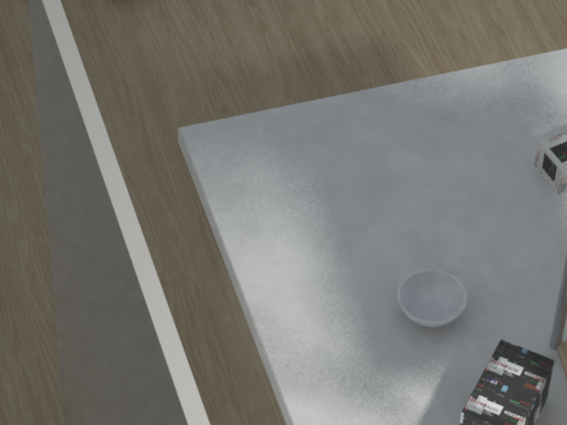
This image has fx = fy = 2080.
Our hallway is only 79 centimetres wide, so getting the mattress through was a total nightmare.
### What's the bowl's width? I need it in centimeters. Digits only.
8

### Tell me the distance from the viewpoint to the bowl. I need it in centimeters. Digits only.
256

